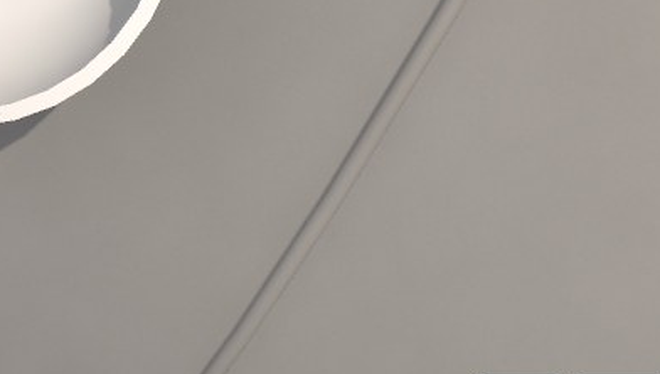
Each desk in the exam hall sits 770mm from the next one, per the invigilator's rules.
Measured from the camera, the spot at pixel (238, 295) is 222mm away.
